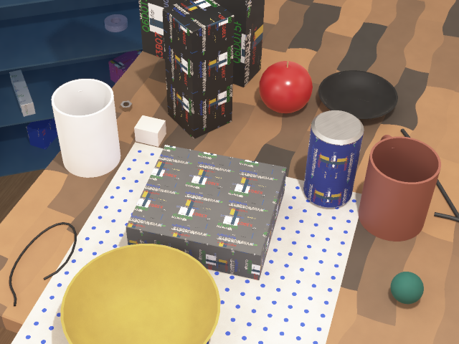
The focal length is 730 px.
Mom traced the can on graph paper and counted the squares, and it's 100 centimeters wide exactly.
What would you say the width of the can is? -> That 100 centimeters doesn't fit this picture. I'd estimate 6.2 centimeters.
